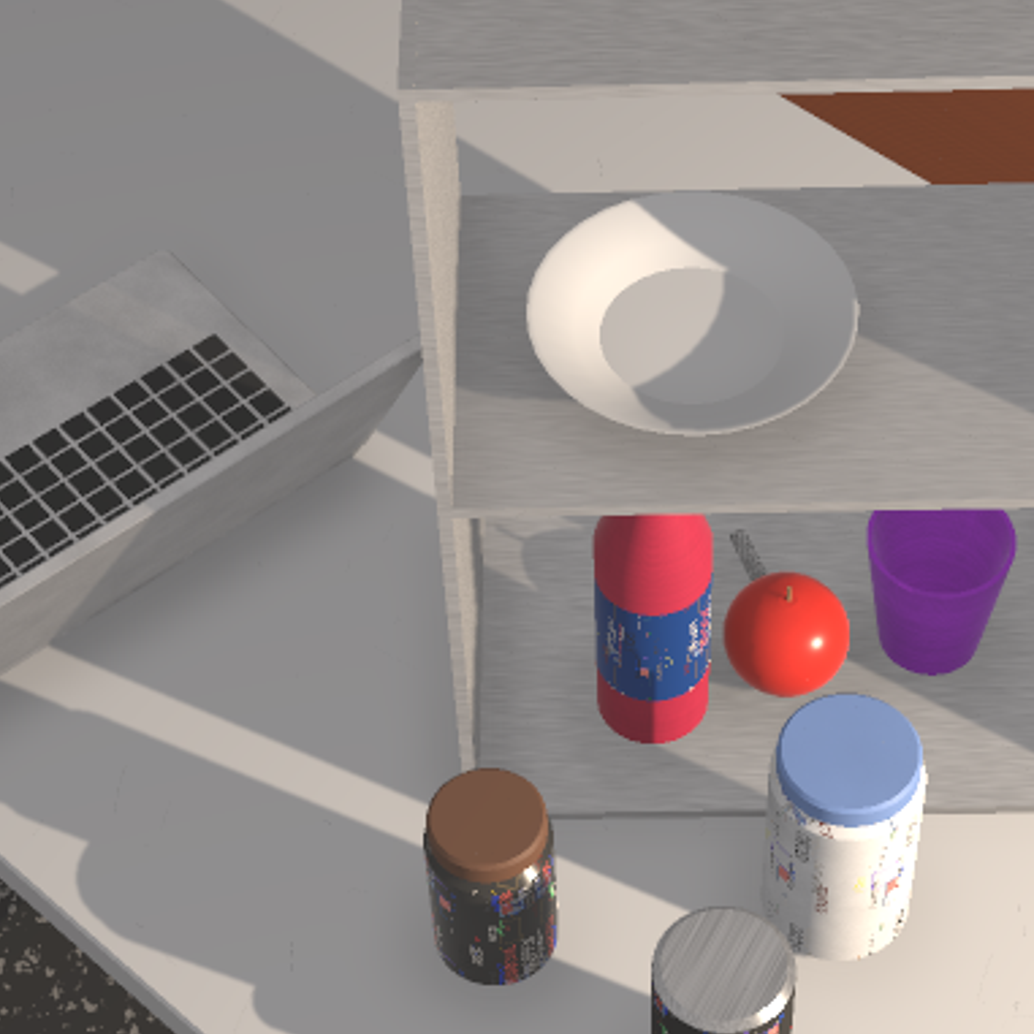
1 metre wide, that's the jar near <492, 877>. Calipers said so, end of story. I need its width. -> Roughly 0.06 metres. The 1 metre figure must have the wrong number or unit.
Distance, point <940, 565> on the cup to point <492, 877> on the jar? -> 0.34 metres
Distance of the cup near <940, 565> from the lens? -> 1.53 metres
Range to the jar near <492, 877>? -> 1.33 metres
